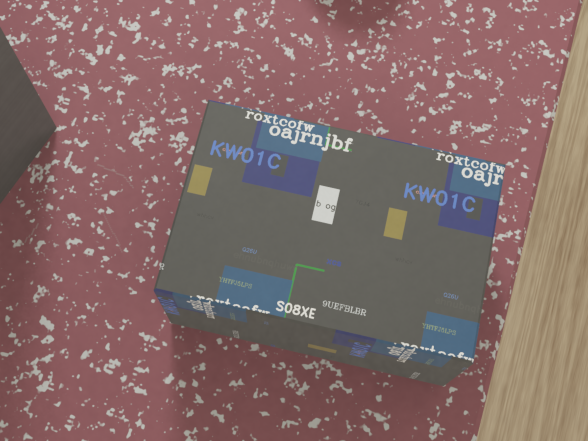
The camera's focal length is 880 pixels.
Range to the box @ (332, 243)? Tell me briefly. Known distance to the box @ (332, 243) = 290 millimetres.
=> It's 290 millimetres away.
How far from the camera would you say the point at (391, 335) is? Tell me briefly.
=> 281 millimetres.
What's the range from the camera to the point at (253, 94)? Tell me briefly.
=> 365 millimetres.
